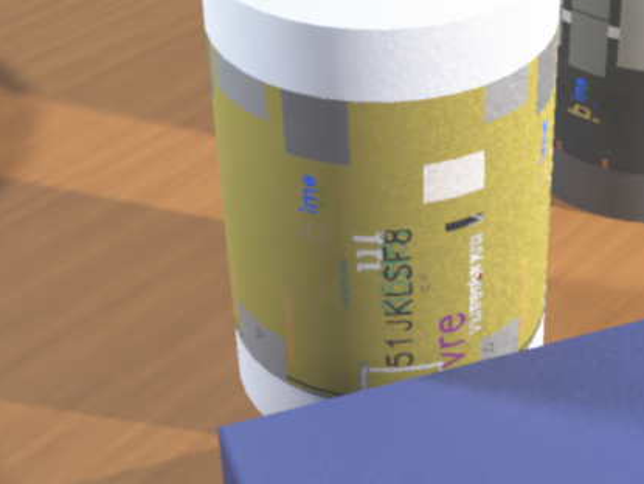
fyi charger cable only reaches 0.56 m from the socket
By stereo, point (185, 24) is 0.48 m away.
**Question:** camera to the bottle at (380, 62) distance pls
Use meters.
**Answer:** 0.27

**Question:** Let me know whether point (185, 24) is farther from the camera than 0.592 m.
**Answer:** No

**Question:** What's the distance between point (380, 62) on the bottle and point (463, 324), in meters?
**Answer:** 0.064

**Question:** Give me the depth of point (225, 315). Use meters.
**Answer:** 0.368

